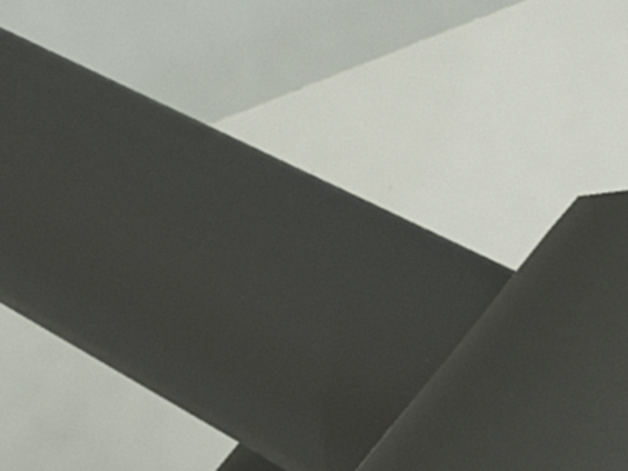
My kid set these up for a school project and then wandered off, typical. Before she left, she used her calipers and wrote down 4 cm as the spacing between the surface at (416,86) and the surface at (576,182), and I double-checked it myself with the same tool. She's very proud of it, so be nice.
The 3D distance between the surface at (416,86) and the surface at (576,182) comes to 4 cm.
